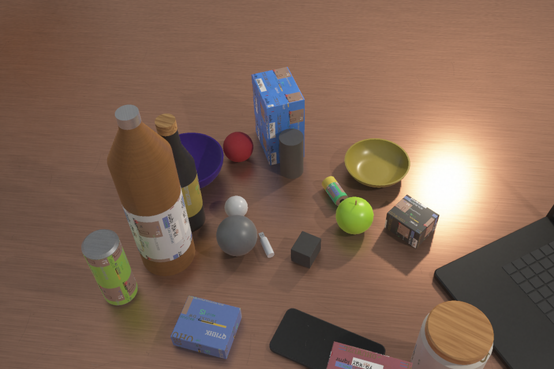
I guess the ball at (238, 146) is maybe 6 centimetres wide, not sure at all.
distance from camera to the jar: 70 centimetres
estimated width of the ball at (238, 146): 5 centimetres
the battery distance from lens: 101 centimetres
